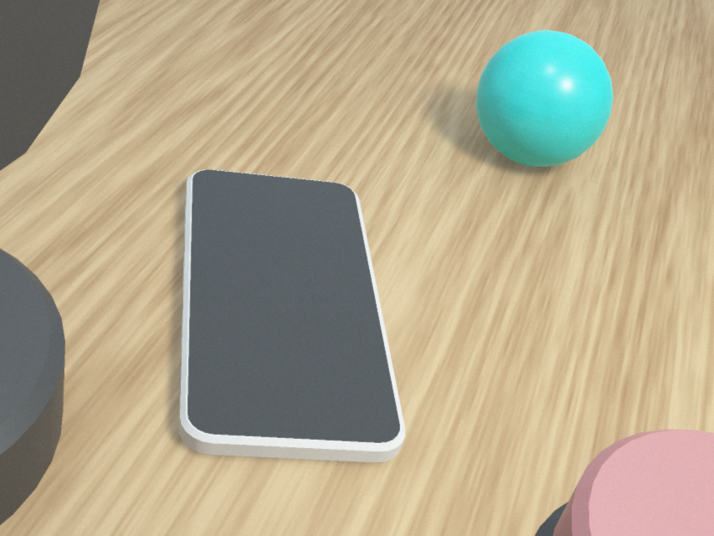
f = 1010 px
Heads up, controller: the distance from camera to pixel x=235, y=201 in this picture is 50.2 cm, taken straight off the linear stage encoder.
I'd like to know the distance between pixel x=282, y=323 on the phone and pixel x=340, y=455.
Straight line: 7.1 cm.
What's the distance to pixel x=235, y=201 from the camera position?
From what you told me, 50.2 cm.
